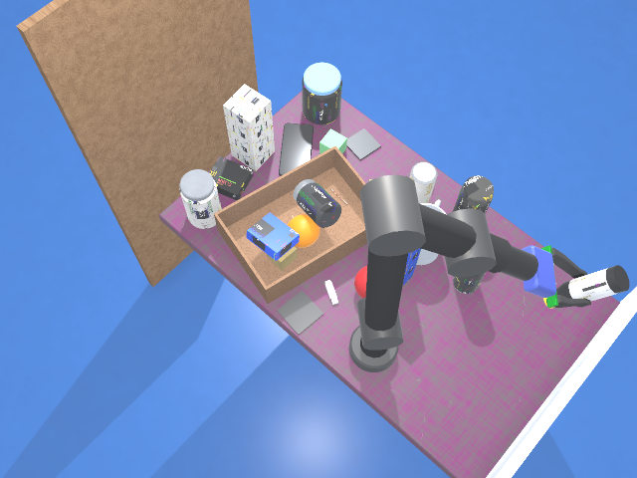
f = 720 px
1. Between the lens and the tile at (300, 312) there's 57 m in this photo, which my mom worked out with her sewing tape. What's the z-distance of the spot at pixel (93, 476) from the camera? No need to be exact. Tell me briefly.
The camera is 79 in from the spot at pixel (93, 476).
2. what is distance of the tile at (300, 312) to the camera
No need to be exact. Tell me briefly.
57 m can't be right. It looks like about 57 in.
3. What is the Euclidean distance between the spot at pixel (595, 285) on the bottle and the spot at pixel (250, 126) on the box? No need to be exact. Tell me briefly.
Approximately 28 in.
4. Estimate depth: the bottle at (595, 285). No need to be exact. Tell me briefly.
Approximately 47 in.
